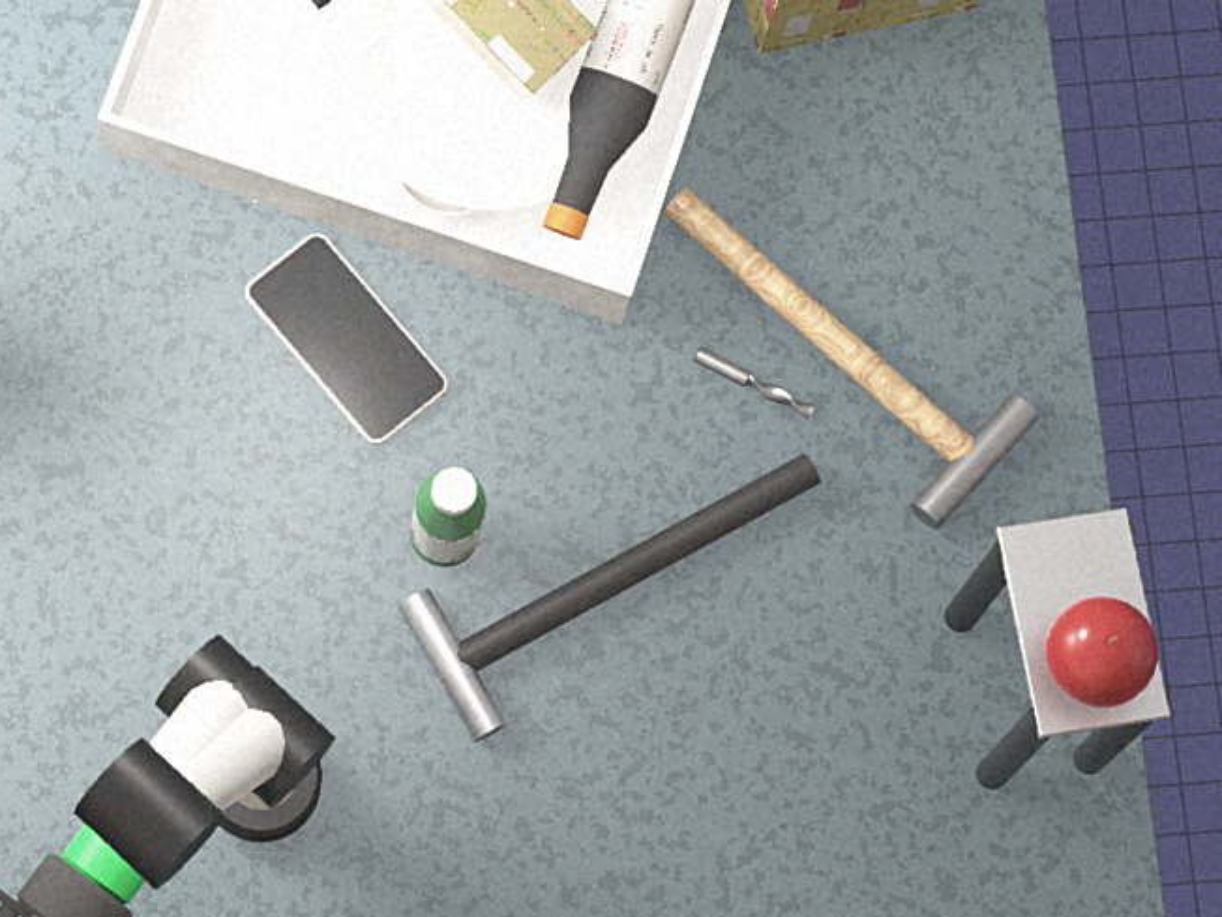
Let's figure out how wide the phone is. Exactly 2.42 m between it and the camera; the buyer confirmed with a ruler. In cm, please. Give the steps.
Depth ≈ 242.0 cm, as given
Edge pixels: (307, 372), (384, 306)
Size in pixels = √((384 - 307)² + (372 - 306)²) = 101 px
Focal length ≈ 4640 px
Real size = depth · size in pixels / focal length = 242.0 · 101 / 4640 = 5.3 cm
